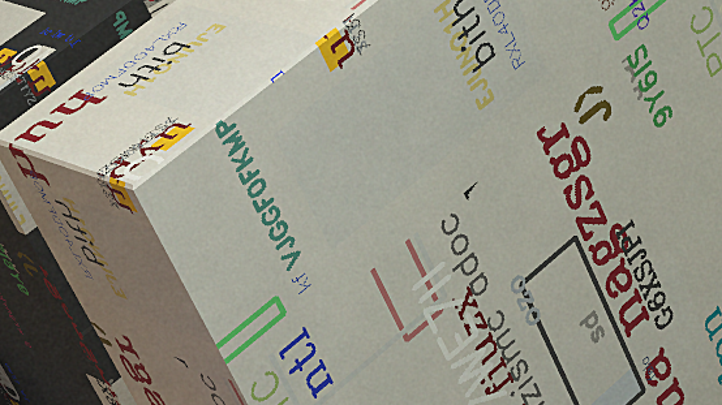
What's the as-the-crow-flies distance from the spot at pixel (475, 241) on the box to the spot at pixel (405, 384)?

3.6 cm.

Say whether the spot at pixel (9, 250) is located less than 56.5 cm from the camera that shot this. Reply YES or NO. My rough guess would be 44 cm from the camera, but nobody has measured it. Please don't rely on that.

NO.

